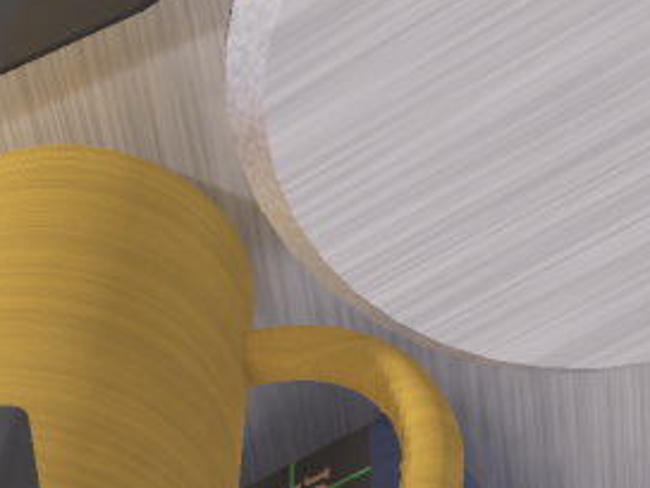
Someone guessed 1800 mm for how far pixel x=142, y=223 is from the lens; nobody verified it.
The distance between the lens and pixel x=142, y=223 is 275 mm.
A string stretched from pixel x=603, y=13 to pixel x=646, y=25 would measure 4 mm.
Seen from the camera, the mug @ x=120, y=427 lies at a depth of 236 mm.
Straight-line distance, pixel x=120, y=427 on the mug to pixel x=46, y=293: 29 mm.
